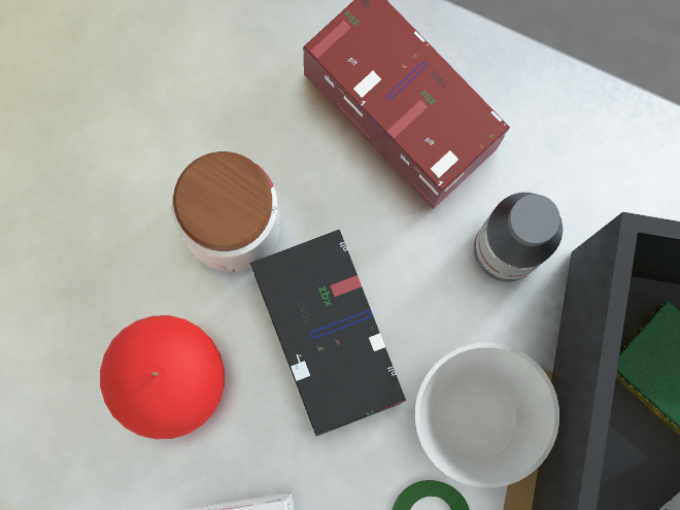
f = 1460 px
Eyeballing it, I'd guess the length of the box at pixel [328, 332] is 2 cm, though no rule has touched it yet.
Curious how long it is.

11.7 cm

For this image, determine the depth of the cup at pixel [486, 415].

99.2 cm

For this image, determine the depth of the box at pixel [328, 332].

92.3 cm

